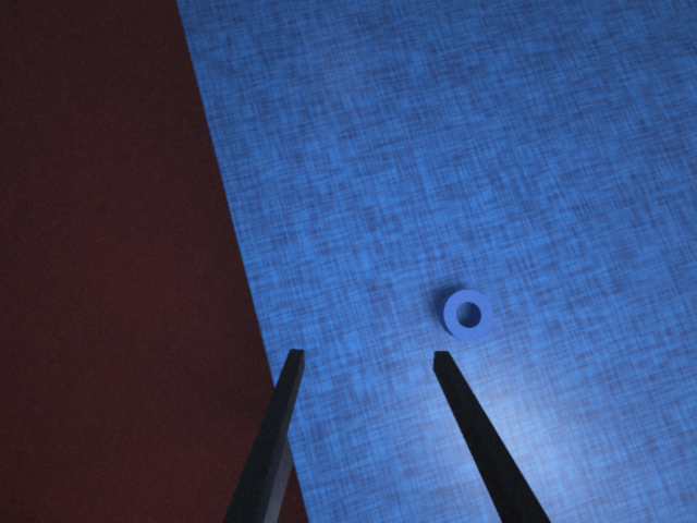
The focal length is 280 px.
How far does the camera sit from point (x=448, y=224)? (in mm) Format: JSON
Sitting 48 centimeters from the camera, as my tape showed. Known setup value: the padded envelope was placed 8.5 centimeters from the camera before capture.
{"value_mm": 480}
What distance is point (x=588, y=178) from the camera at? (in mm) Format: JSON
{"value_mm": 500}
